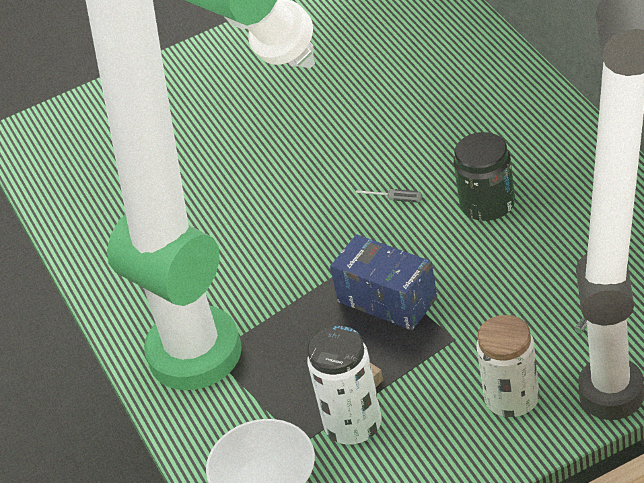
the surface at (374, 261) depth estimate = 2.29 metres
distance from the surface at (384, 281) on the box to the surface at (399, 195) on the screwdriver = 0.23 metres
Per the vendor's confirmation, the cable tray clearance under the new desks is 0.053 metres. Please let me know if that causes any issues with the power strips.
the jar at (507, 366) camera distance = 2.09 metres
